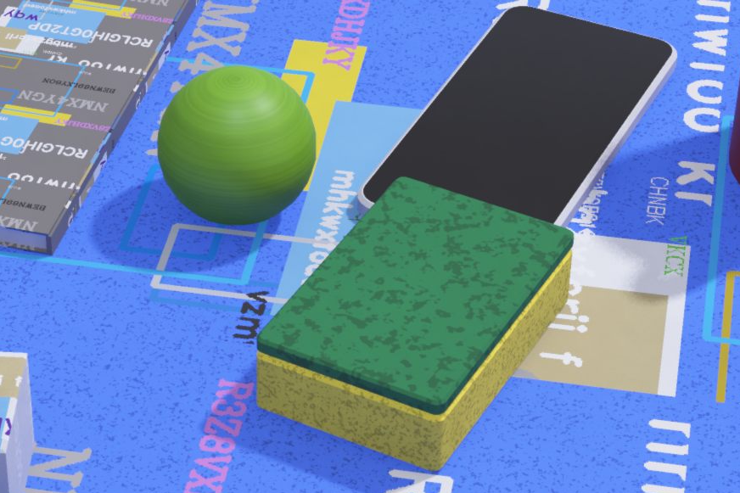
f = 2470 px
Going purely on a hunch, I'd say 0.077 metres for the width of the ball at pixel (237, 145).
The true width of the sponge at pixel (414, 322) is 0.072 metres.
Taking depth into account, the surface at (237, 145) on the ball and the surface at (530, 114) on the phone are 0.136 metres apart.
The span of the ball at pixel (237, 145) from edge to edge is 0.056 metres.
